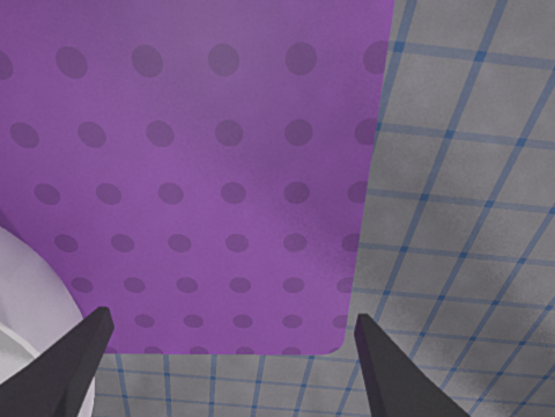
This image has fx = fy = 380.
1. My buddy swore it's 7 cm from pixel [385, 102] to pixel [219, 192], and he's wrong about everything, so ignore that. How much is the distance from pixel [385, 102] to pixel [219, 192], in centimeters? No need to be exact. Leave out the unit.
8
